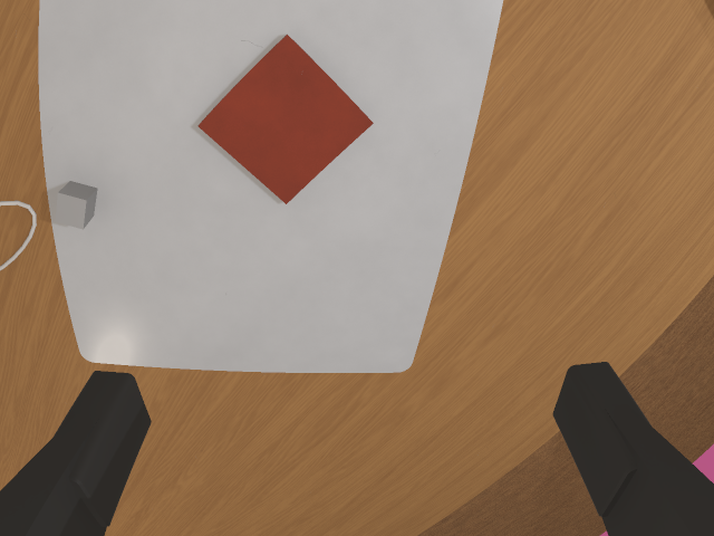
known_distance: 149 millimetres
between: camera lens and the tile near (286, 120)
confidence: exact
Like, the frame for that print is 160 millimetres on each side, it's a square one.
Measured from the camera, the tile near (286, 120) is 149 millimetres away.
